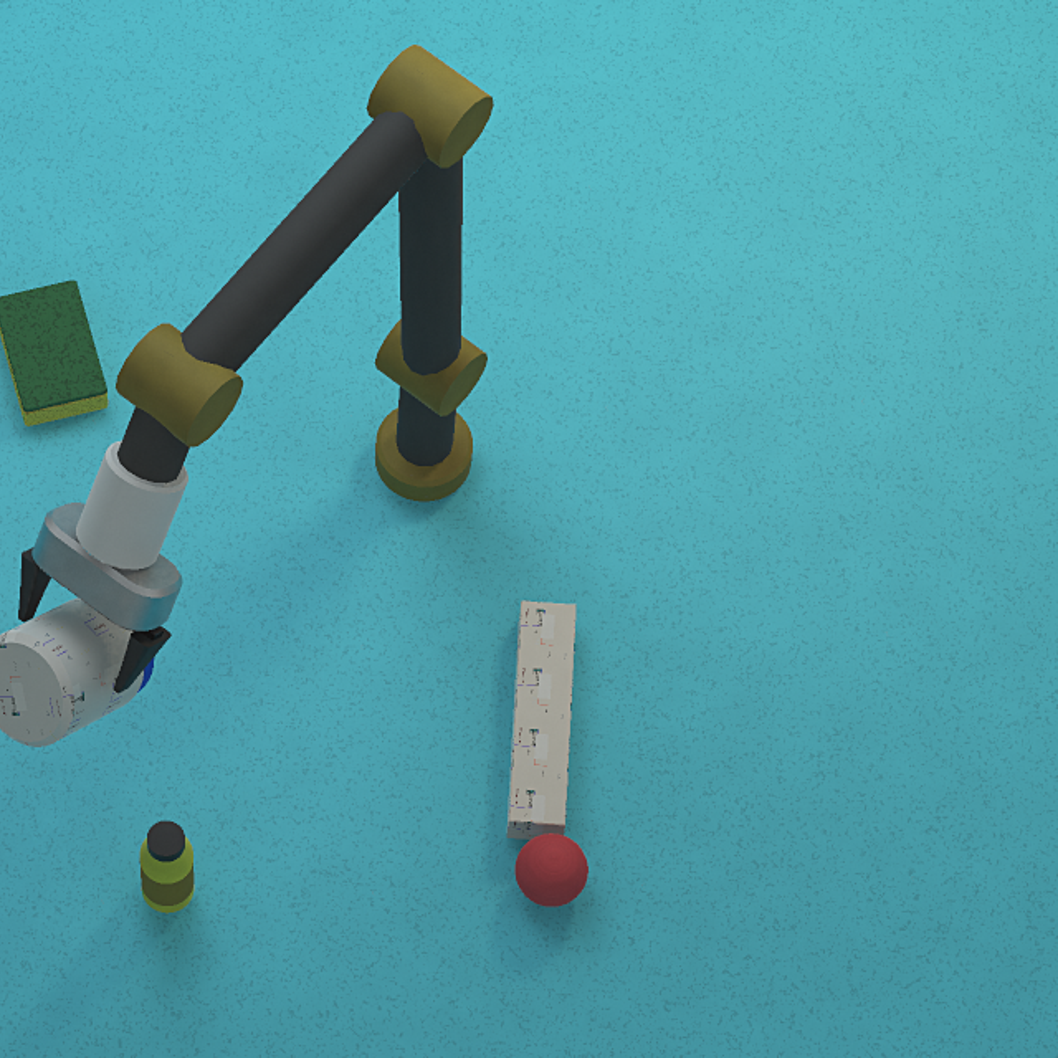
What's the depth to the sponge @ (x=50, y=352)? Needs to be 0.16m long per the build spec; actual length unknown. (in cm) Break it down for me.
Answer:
Actual span ≈ 11.7 cm
Edge pixels: (34, 290), (68, 416)
Apparent span = √((68 - 34)² + (416 - 290)²) = 131 px
Focal length ≈ 4330 px
Depth = focal length × actual span / apparent span = 4330 × 11.7 / 131 = 386.7 cm
